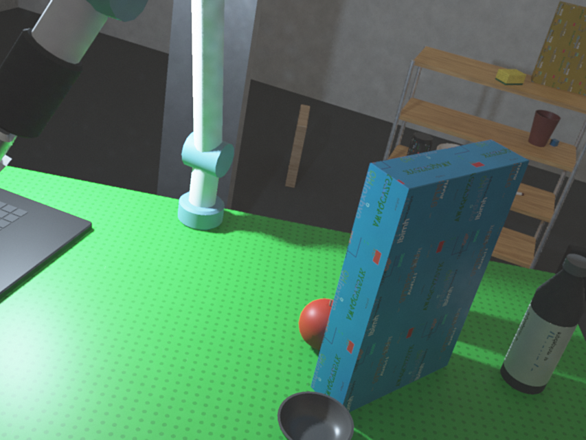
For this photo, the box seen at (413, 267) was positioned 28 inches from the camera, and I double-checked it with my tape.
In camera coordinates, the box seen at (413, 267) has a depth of 28 inches.
